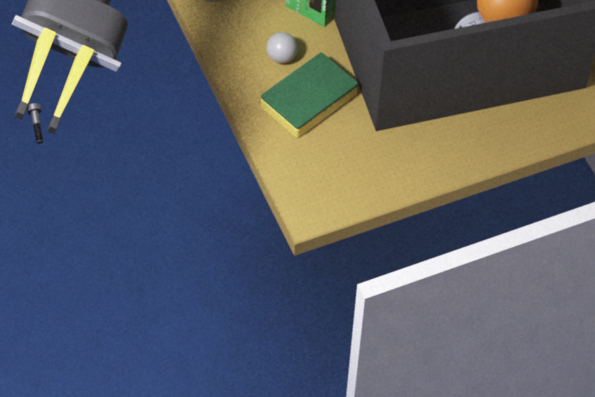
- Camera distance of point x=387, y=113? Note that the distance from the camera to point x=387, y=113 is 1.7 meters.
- 1.7 meters
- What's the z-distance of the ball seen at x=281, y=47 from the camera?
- 1.74 meters
